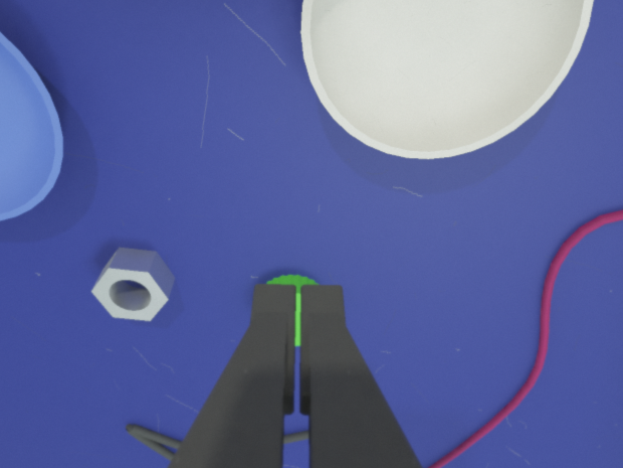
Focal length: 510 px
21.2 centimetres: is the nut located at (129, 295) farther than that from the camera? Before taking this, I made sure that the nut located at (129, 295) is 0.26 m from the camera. yes
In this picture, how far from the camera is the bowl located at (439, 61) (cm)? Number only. 19.7
